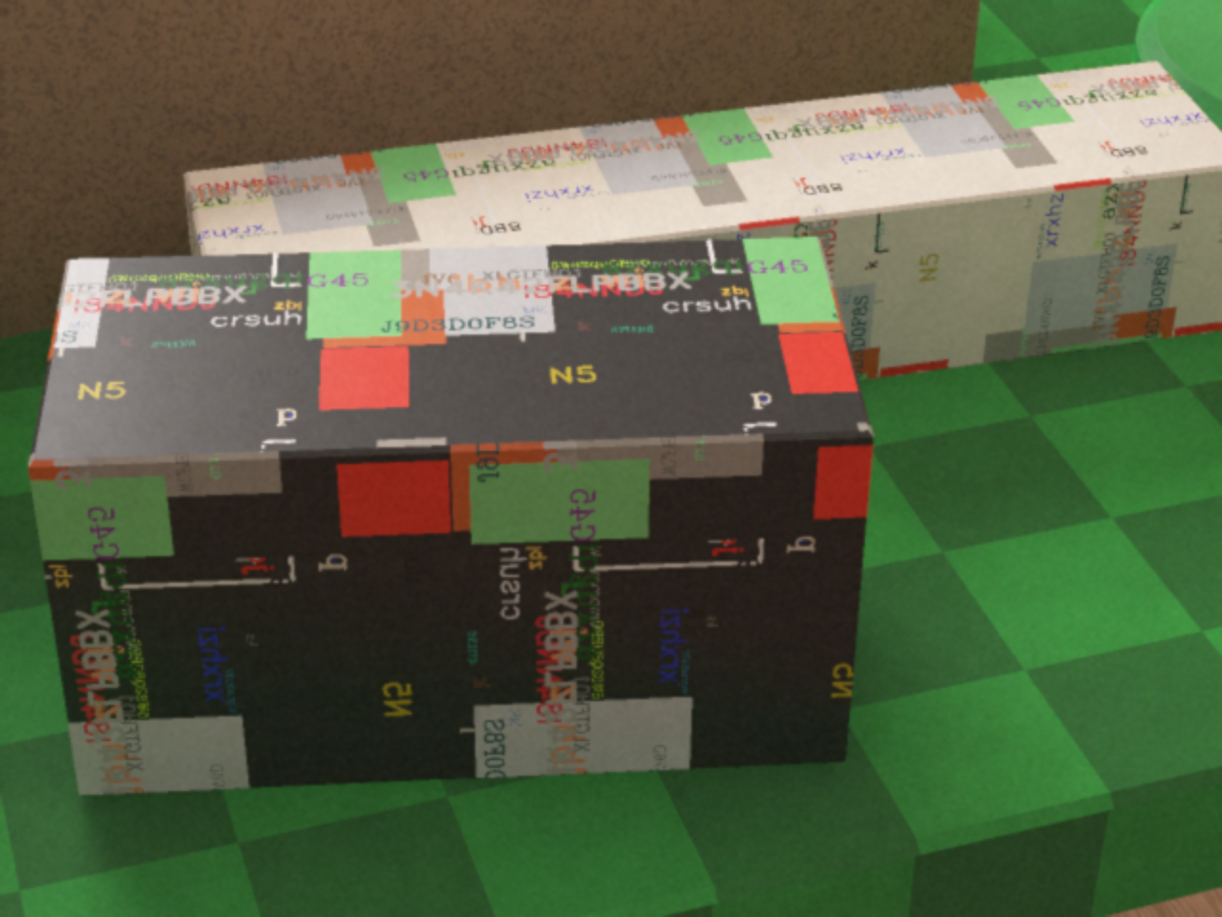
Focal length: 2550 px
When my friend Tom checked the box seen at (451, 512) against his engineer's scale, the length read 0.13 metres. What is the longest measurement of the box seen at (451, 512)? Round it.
0.13 metres.
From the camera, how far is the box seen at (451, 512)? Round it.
0.4 metres.
